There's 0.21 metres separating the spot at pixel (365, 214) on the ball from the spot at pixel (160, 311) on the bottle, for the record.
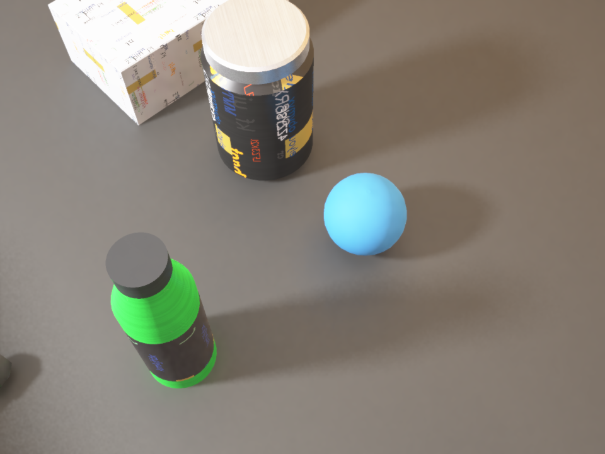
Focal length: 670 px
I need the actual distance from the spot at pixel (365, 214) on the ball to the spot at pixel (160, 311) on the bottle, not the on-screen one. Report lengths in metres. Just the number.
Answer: 0.21
